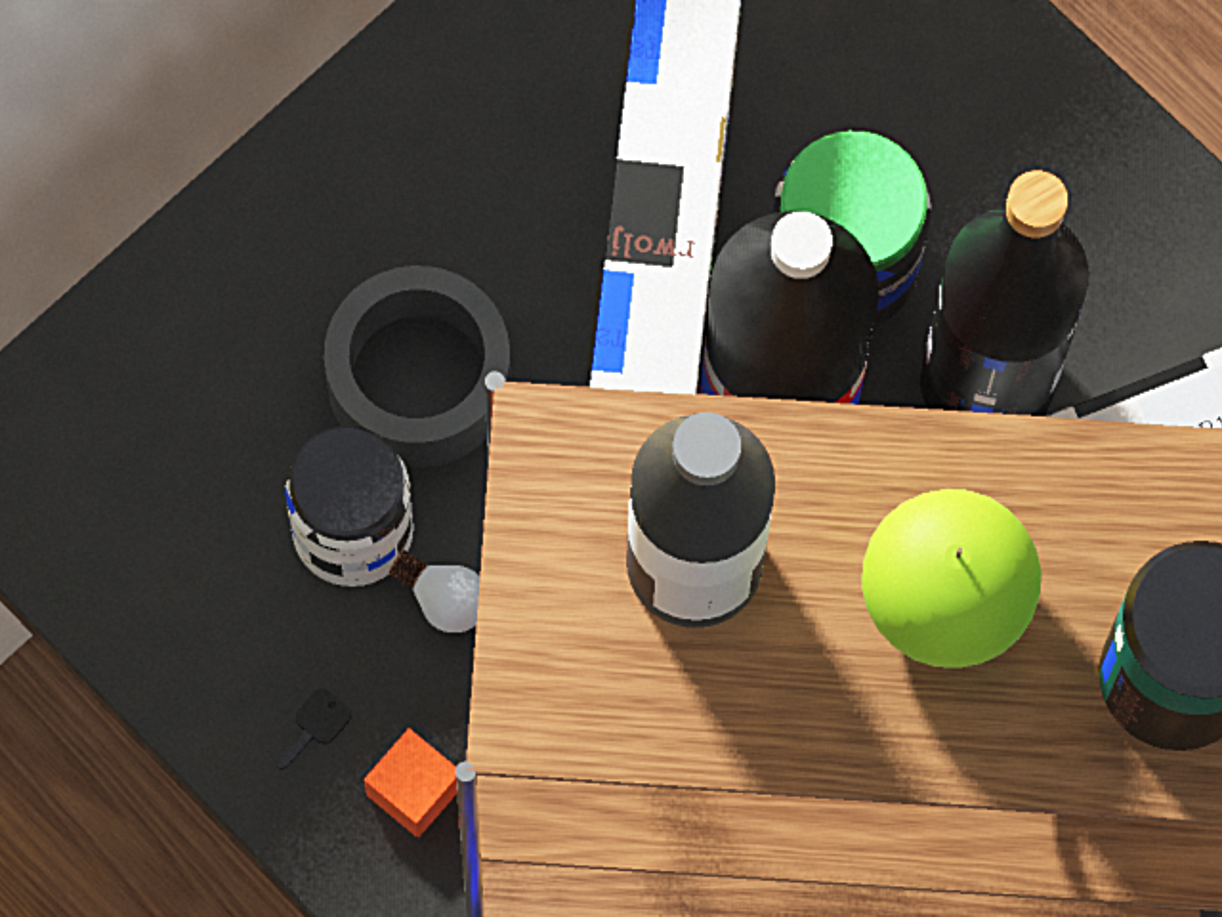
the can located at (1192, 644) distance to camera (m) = 2.23
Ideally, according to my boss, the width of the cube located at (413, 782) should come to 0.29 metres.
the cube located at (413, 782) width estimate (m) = 0.04
